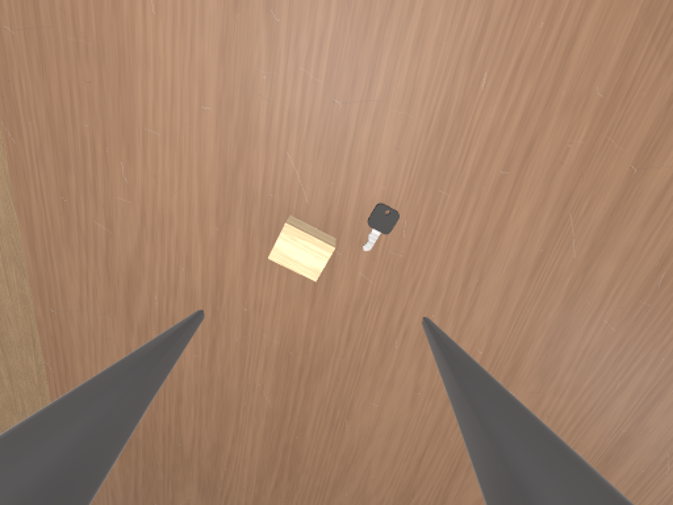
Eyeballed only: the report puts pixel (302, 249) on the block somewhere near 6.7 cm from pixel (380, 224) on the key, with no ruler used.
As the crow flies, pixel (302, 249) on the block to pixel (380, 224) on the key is 6.5 cm.
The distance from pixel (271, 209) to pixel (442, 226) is 14 cm.
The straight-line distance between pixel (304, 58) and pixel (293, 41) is 1.2 cm.
